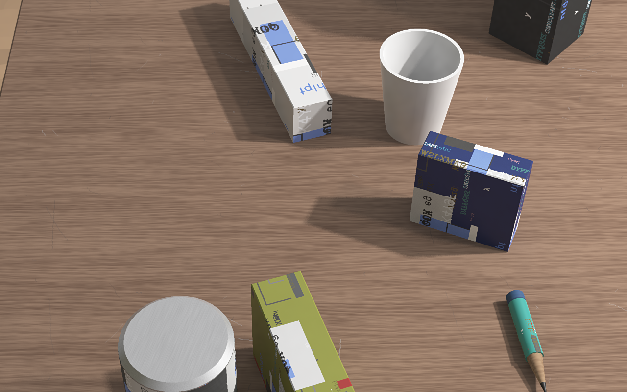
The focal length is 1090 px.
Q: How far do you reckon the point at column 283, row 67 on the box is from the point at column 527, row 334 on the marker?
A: Approximately 328 millimeters
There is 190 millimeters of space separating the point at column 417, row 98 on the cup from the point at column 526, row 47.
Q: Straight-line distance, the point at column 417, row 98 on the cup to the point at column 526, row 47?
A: 190 millimeters
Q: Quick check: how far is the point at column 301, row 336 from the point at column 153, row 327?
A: Approximately 98 millimeters
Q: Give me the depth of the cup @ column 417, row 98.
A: Approximately 912 millimeters
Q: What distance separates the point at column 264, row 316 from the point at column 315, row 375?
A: Approximately 57 millimeters
